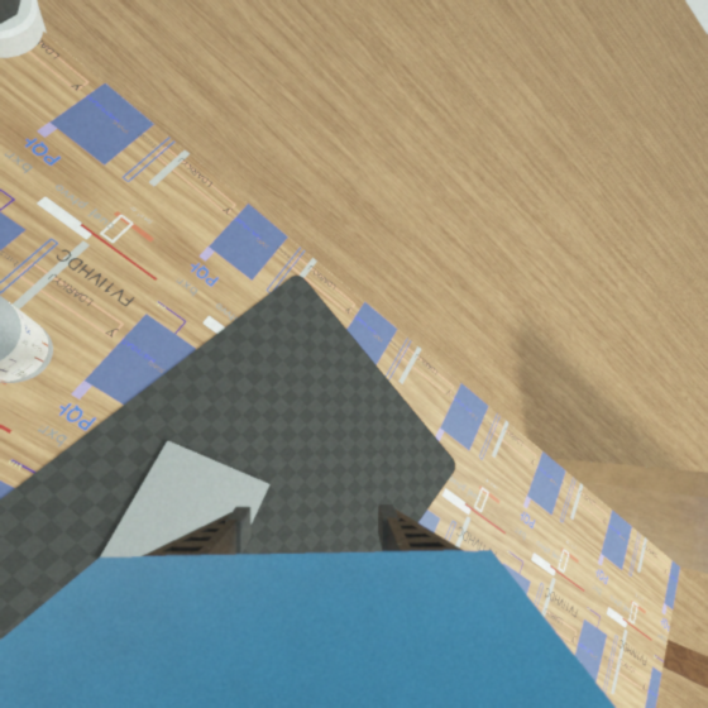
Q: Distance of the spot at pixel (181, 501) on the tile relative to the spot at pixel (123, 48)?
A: 1.335 m
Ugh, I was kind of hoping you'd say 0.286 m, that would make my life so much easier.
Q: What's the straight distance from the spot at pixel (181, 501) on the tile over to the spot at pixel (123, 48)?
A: 1.335 m
